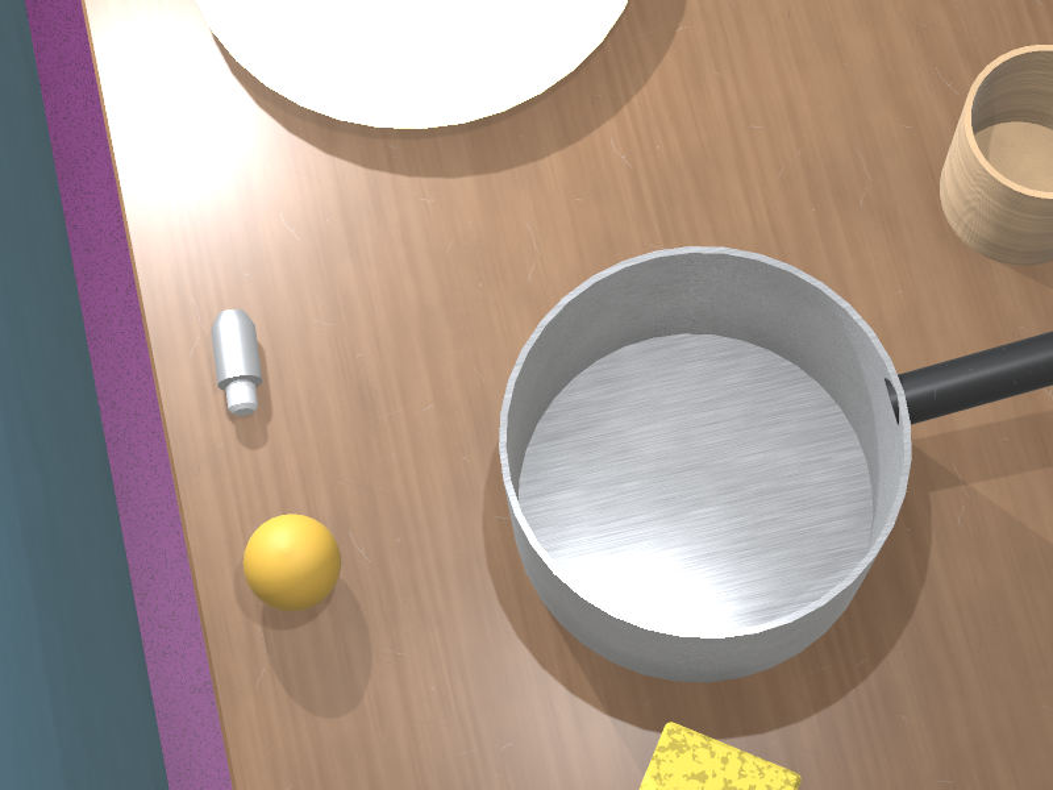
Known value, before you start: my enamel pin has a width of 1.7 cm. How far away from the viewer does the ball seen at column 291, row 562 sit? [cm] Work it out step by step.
Actual size ≈ 4.1 cm
Opposite edges: (244, 562), (340, 562)
Size in pixels = 340 − 244 = 96 px
Focal length ≈ 2390 px
Distance = focal length × actual size ÷ size in pixels = 2390 × 4.1 ÷ 96 = 102.1 cm
